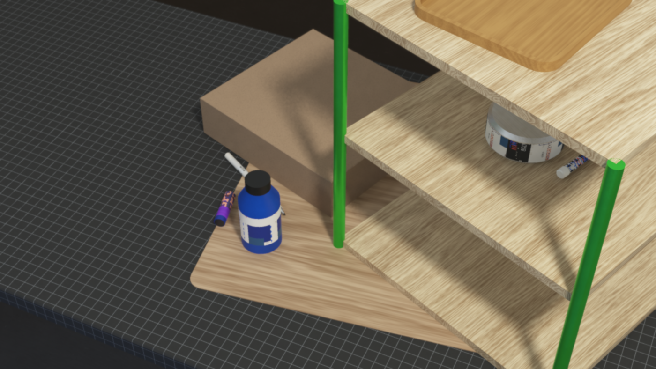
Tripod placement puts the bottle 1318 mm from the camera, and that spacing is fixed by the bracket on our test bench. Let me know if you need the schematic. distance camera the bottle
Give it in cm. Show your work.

Distance from the camera ≈ 131.8 cm (as stated)
There's nothing to calculate: the depth is 131.8 cm.
